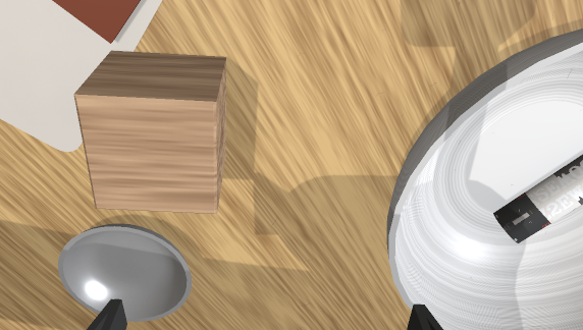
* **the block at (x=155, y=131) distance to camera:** 19 centimetres
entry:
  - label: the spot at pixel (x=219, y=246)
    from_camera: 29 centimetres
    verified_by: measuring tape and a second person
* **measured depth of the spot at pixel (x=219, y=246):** 29 centimetres
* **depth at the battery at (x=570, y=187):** 25 centimetres
